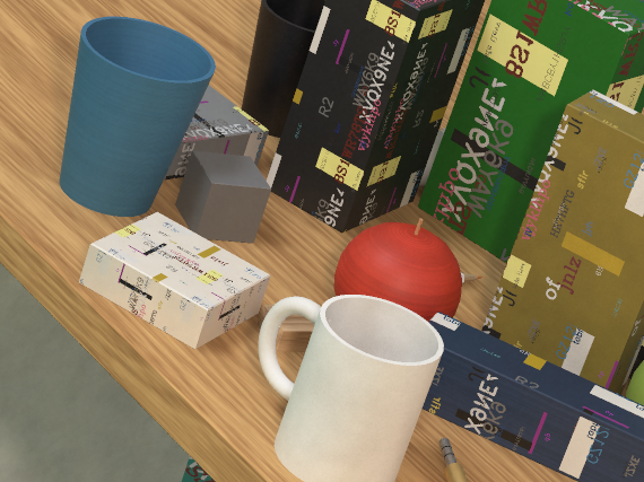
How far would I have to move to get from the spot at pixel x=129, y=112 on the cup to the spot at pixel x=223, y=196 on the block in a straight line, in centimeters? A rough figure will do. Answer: 8
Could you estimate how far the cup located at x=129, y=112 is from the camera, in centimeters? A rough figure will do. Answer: 169
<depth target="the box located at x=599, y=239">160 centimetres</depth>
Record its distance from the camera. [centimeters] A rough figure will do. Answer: 160
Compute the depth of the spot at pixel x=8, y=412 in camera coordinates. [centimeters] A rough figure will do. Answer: 259
